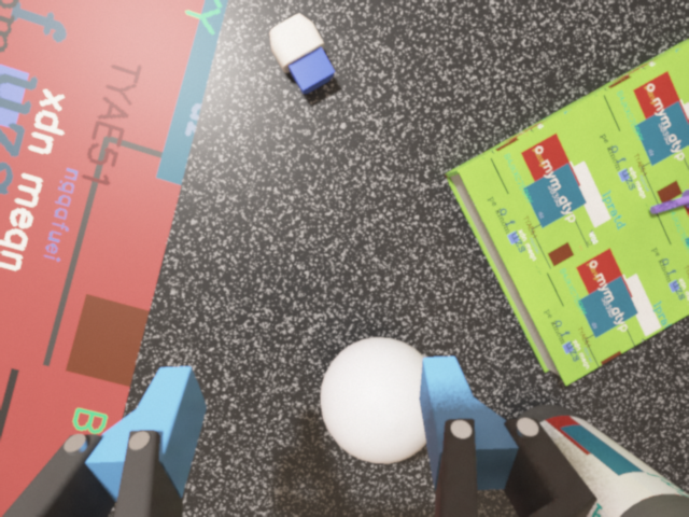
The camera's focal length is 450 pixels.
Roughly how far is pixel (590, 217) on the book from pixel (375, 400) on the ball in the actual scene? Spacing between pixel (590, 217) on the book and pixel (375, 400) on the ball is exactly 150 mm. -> 150 mm
